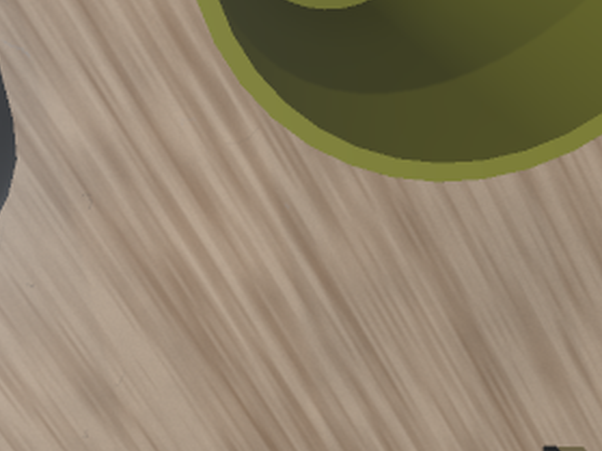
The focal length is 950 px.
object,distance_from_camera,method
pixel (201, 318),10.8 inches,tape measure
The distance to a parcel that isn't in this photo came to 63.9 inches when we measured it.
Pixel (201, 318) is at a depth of 10.8 inches.
